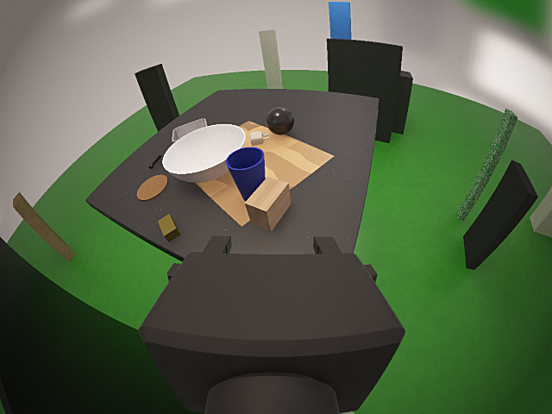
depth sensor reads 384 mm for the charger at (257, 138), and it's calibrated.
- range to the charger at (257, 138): 384 mm.
